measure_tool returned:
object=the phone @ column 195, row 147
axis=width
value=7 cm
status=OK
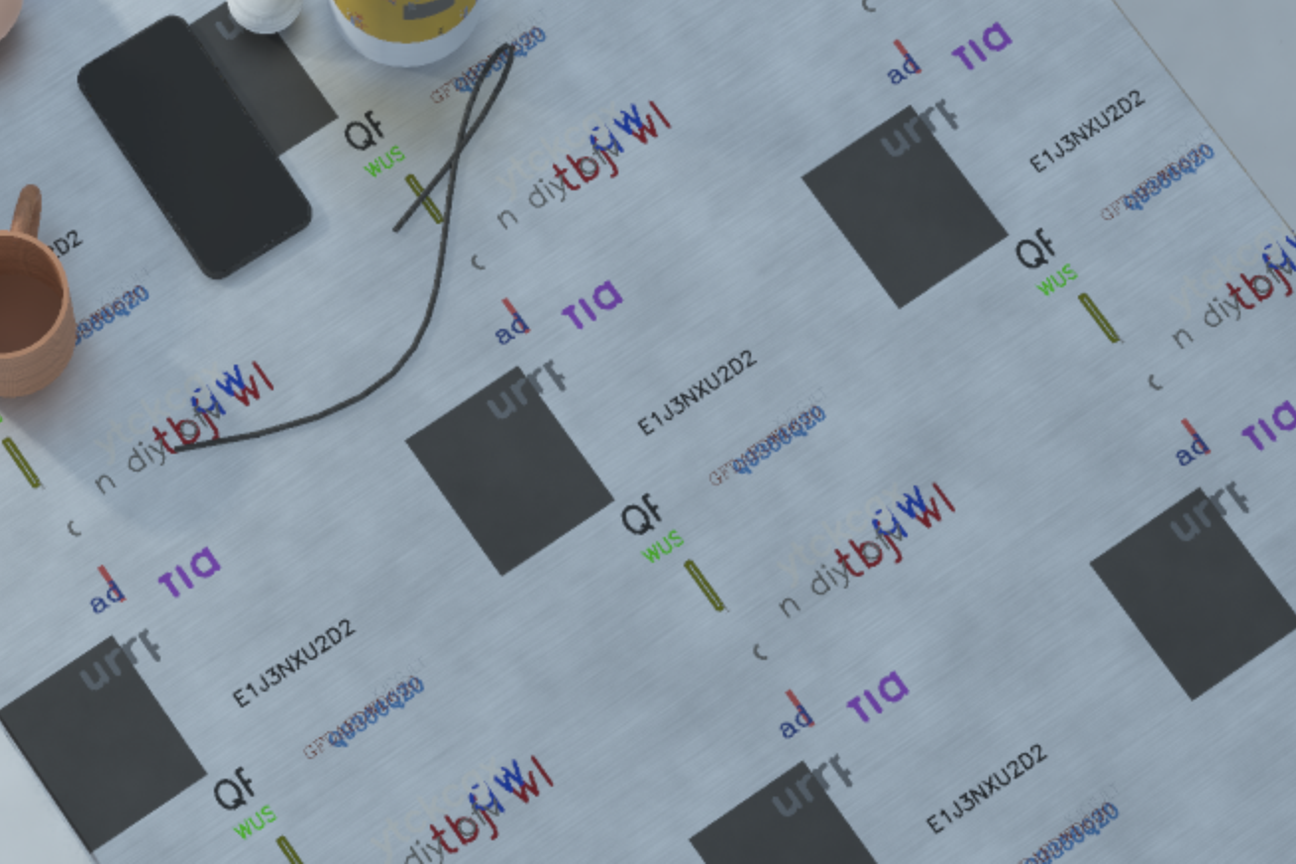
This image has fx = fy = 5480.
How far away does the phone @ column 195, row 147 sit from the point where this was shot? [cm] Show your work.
True span = 7.0 cm, as given
Edge pixels: (143, 181), (247, 111)
Span in the image = sqrt((247 - 143)^2 + (181 - 111)^2) = 125 px
Distance = focal length * true span / span in the image = 5480 * 7.0 / 125 = 306.9 cm
